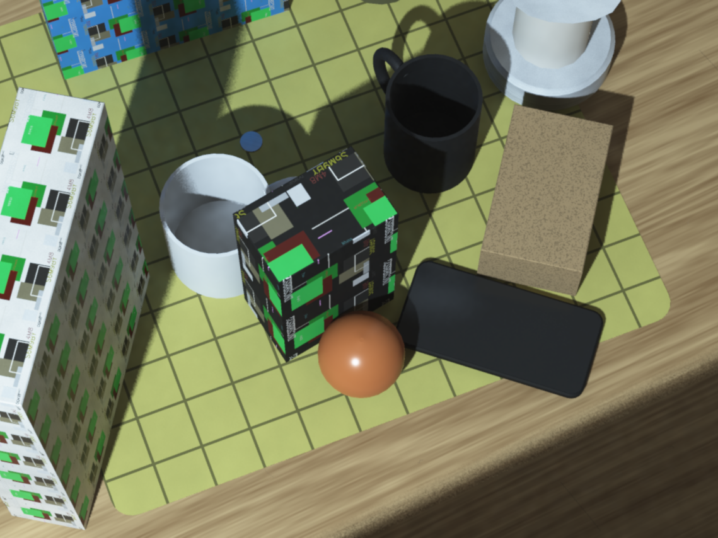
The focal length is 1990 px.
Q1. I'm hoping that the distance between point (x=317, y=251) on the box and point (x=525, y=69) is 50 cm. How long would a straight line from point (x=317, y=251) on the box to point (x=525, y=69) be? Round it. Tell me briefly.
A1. roughly 30 cm

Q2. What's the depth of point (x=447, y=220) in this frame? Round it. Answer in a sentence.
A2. The camera is 160 cm from point (x=447, y=220).

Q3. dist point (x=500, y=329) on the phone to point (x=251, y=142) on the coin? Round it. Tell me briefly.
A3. Looks like 26 cm.

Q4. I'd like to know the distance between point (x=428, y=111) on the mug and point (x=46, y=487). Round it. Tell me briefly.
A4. Roughly 46 cm in a straight line.

